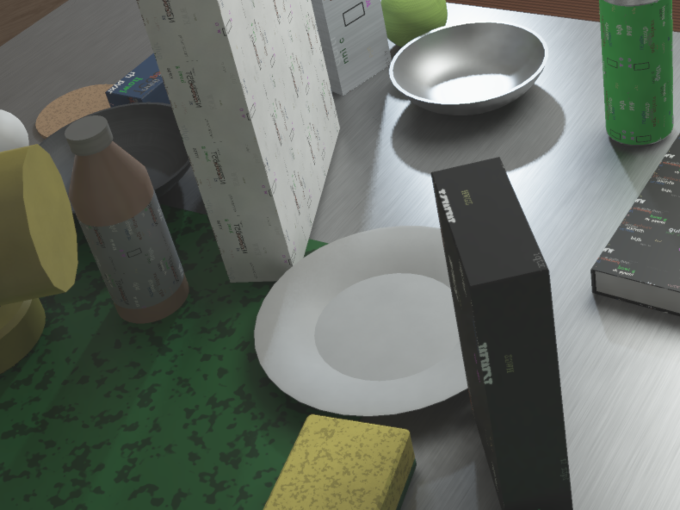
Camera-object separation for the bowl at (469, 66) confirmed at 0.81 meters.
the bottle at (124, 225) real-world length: 0.13 meters
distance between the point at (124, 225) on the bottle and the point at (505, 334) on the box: 0.27 meters
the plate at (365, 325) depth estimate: 0.61 meters
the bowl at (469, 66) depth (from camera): 0.81 meters
